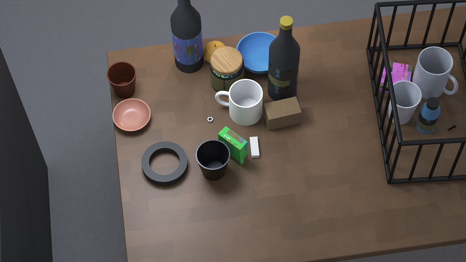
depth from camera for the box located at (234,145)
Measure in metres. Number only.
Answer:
2.26
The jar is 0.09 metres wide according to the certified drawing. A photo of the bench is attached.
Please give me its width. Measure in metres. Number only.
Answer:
0.09
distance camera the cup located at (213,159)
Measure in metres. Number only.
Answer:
2.44
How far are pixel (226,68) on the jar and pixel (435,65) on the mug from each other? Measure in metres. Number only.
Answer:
0.58
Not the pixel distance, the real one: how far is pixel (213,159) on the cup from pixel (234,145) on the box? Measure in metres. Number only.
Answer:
0.1
